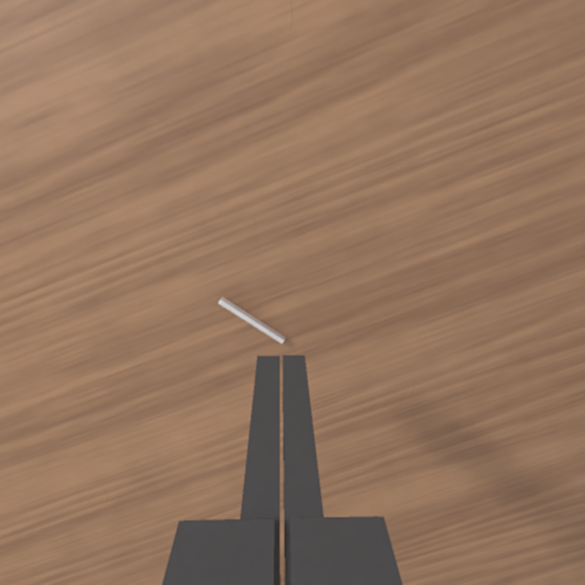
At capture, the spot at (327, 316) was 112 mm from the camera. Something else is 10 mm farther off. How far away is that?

Going by the figure you gave, it's 122 mm.

